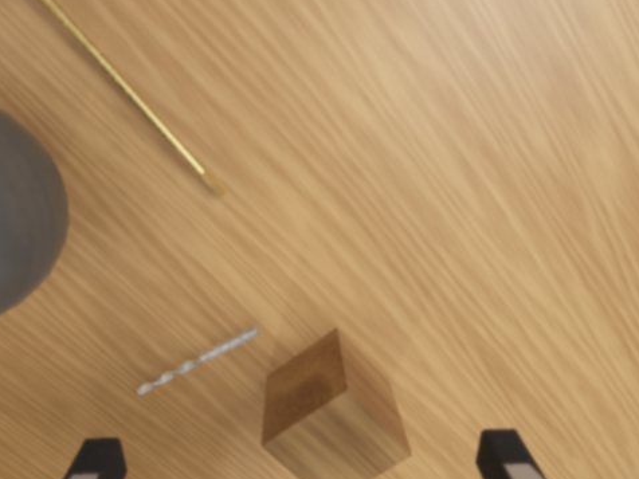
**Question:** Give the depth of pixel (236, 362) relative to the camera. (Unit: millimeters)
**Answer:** The depth is 177 millimeters.

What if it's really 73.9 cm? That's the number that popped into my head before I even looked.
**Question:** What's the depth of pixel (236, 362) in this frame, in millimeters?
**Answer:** Around 177 millimeters.

